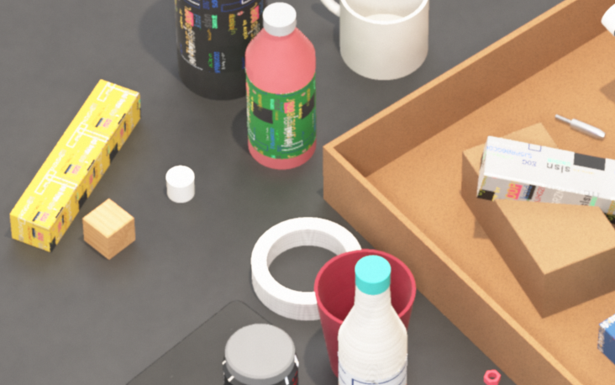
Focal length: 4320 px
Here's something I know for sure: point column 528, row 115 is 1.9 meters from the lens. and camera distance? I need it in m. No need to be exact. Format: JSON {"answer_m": 1.9}
